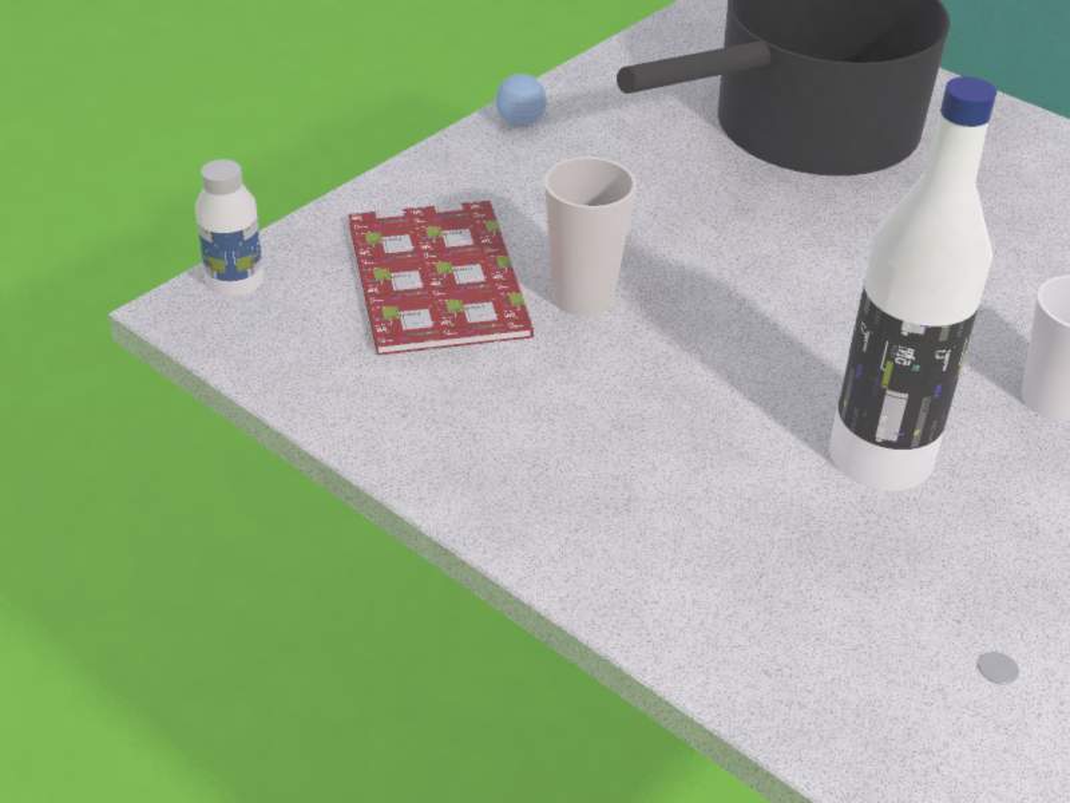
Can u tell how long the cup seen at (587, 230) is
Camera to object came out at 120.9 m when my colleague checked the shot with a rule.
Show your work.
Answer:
120.9 m can't be right, so I'll go by the picture.
Depth ≈ 120.9 cm
Opposite edges: (590, 157), (590, 315)
Size in the image = 315 − 157 = 158 px
Focal length ≈ 1530 px
Real size = depth × size in the image ÷ focal length = 120.9 × 158 ÷ 1530 = 12.5 cm
